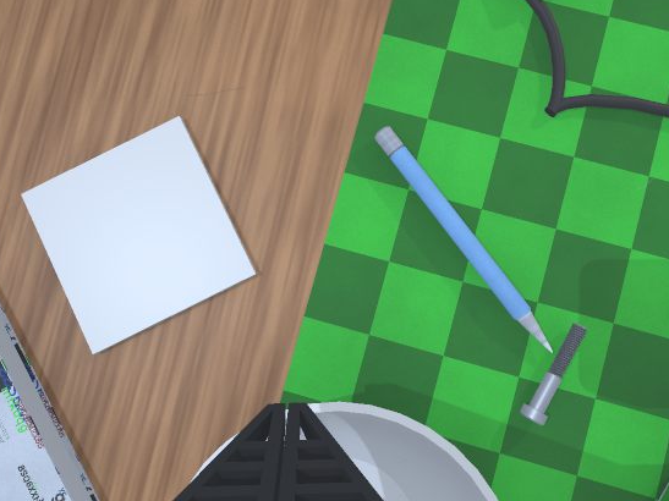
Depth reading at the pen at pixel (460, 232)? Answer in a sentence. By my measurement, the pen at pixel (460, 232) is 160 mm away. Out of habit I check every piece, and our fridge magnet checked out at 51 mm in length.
The answer is 160 mm.
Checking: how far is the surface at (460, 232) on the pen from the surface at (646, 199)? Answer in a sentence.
I get 58 mm.
